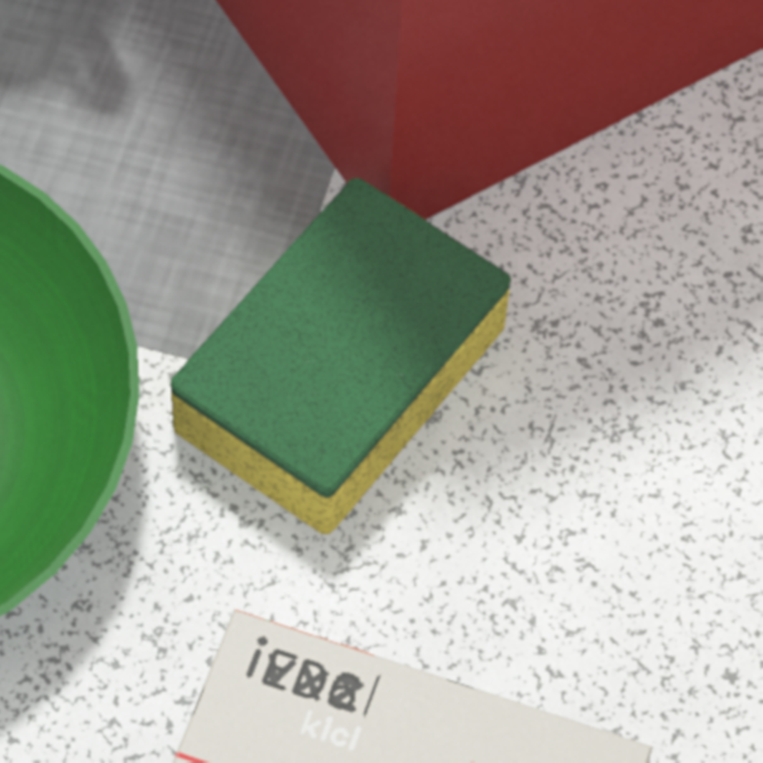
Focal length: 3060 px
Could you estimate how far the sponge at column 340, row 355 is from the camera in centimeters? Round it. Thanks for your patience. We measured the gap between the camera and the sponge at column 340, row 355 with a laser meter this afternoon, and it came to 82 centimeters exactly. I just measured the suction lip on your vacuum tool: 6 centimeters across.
82 centimeters
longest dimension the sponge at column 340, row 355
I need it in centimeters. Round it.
9 centimeters
